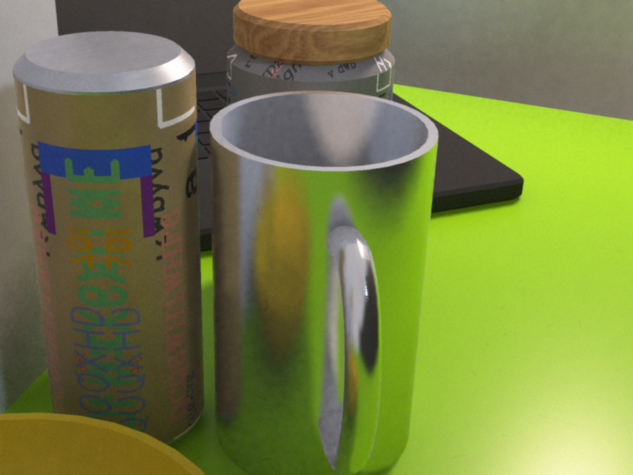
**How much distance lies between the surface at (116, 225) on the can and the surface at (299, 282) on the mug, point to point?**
Approximately 5.6 cm

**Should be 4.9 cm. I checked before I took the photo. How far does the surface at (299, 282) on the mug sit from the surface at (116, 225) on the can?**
4.9 cm

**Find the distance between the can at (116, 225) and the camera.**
Approximately 23.8 cm

